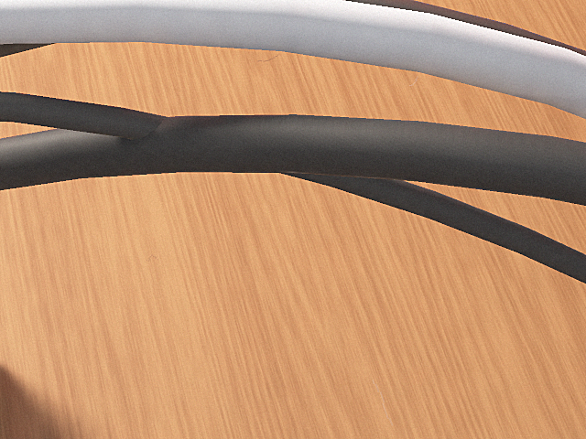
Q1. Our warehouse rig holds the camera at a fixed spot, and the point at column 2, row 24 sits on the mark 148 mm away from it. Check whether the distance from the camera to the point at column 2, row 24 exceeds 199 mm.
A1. no

